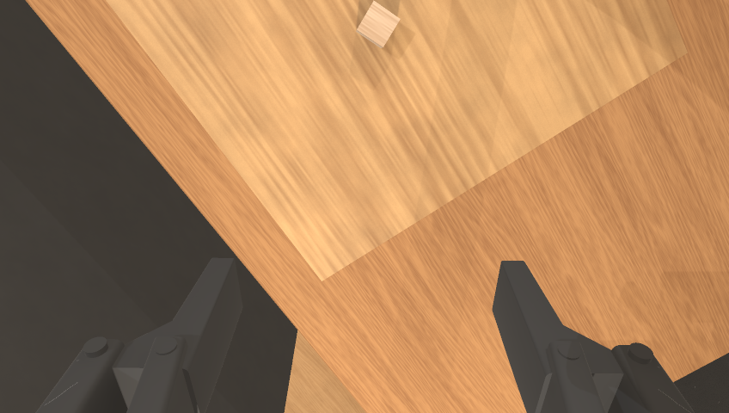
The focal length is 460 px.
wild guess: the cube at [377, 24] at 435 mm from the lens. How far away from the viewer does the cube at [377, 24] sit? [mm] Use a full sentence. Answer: The range from the camera to the cube at [377, 24] is 356 millimetres.
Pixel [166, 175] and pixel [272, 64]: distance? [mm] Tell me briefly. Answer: Straight-line distance, pixel [166, 175] to pixel [272, 64]: 760 millimetres.
